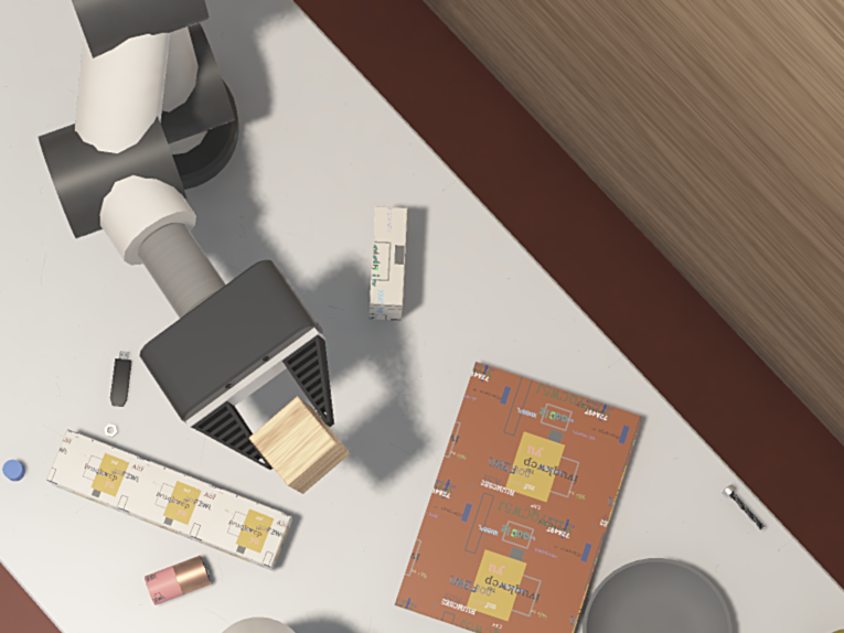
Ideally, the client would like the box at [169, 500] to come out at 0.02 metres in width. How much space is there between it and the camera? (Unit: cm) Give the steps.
True size ~ 4.7 cm
Opposite edges: (158, 527), (179, 473)
Size in pixels = sqrt((179 - 158)**2 + (527 - 473)**2) = 58 px
Focal length ~ 2170 px
Distance from the camera = focal length * true size / size in pixels = 2170 * 4.7 / 58 = 175.8 cm
